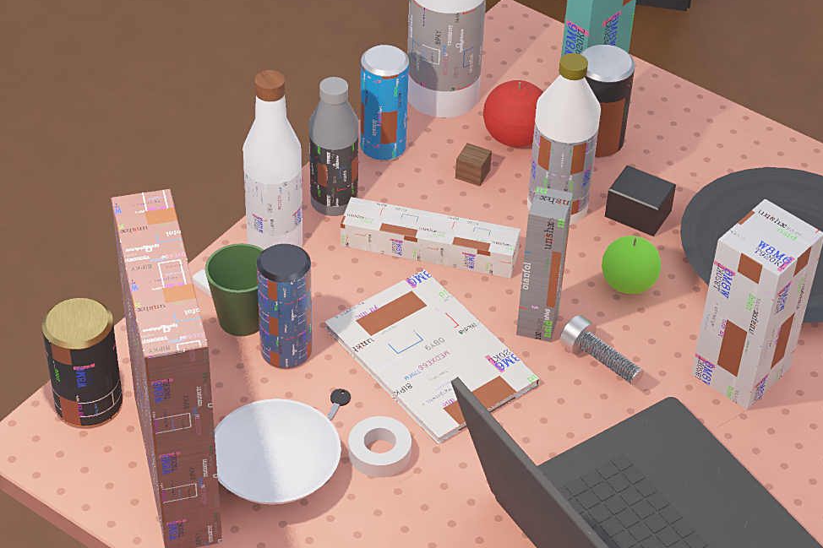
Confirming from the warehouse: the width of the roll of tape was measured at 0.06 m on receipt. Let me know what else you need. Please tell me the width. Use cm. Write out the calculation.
Physical size = 6.0 cm, as given
No estimate is needed, so the answer is 6.0 cm.
